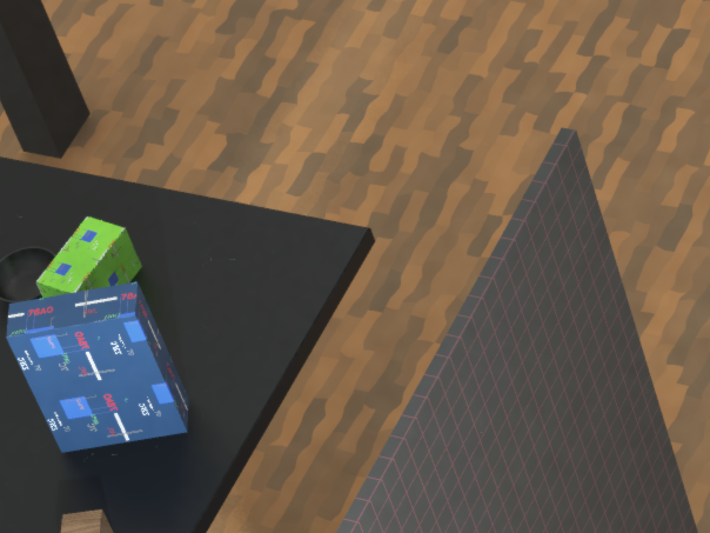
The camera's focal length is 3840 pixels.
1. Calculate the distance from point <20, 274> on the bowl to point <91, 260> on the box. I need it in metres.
0.16 m
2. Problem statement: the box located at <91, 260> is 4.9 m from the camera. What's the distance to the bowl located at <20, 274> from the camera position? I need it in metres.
5.02 m
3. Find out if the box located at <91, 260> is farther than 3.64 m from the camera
Yes
